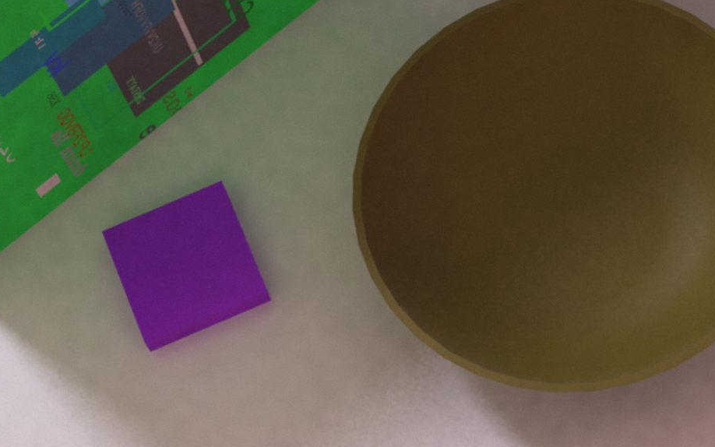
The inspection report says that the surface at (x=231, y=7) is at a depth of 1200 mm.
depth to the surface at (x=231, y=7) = 1200 mm.
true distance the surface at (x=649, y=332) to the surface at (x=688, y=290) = 27 mm.
